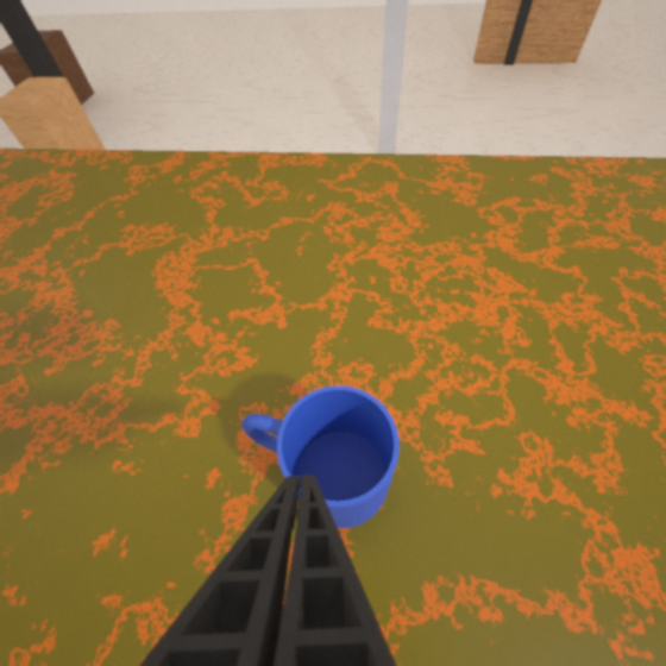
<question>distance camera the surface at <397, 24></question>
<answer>approx. 1.49 meters</answer>
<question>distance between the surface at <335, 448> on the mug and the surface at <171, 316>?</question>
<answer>approx. 0.225 meters</answer>
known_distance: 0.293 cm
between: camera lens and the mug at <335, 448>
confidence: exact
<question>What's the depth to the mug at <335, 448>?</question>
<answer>That 0.293 cm doesn't fit this picture. I'd estimate 0.293 meters.</answer>
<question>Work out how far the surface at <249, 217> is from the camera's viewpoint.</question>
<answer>approx. 0.48 meters</answer>
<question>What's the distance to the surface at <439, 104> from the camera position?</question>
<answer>approx. 2.246 meters</answer>
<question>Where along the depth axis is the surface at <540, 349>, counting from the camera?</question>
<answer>approx. 0.342 meters</answer>
